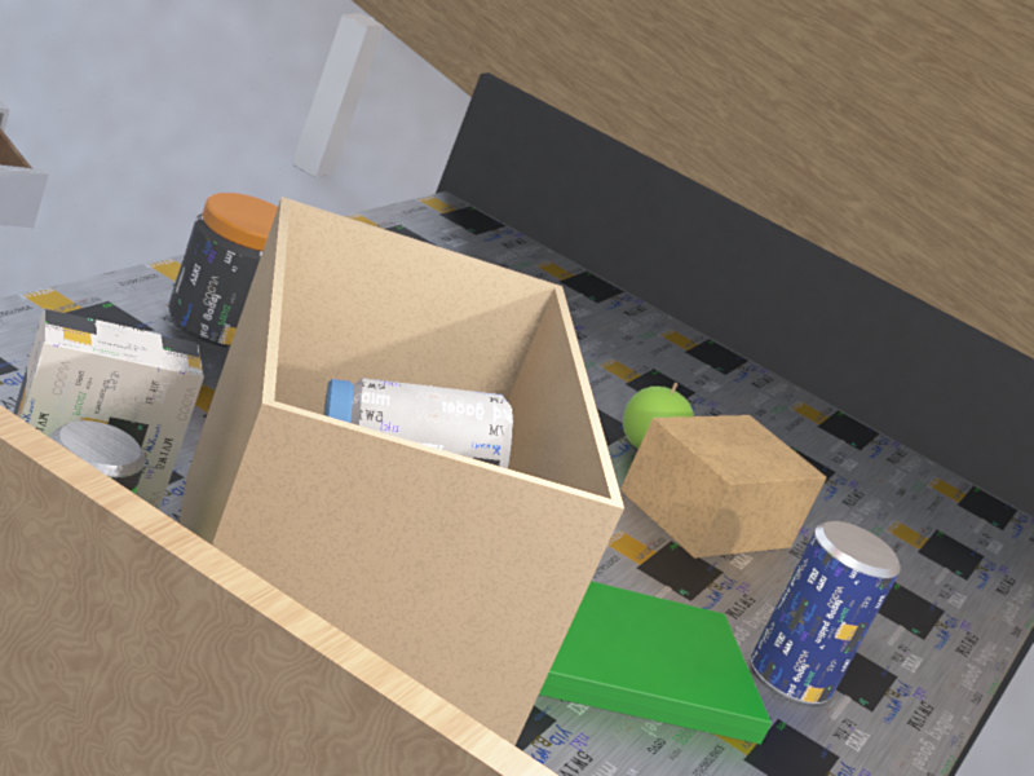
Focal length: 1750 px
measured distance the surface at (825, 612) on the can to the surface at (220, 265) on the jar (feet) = 2
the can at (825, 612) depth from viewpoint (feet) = 4
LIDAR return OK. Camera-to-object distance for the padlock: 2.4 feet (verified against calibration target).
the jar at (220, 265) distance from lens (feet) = 5
